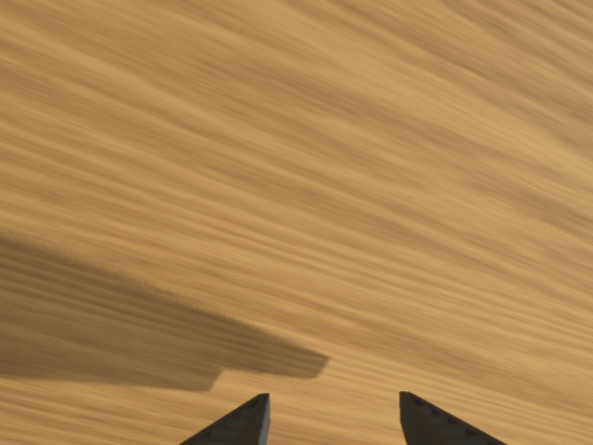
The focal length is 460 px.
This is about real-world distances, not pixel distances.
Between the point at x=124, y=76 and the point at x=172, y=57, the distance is 0.5 in.
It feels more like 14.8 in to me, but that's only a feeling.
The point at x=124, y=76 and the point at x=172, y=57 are 0.5 in apart.
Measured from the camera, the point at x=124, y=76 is 4.2 in away.
